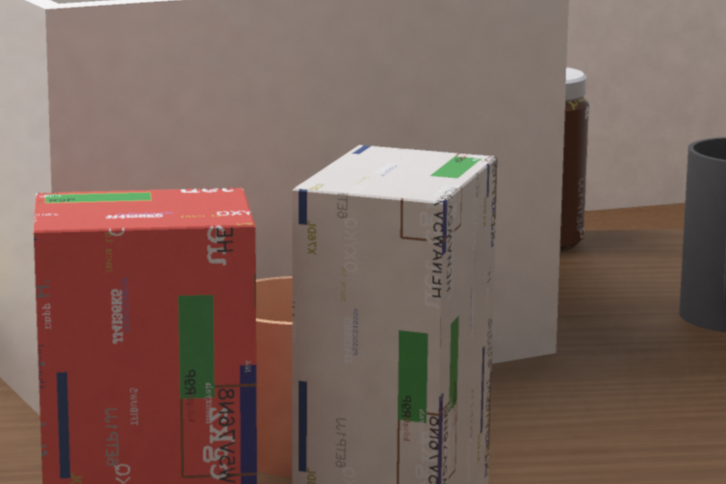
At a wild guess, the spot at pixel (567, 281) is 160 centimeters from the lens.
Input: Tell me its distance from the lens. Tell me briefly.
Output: Roughly 132.8 centimeters.
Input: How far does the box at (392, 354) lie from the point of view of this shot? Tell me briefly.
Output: Roughly 86.7 centimeters.
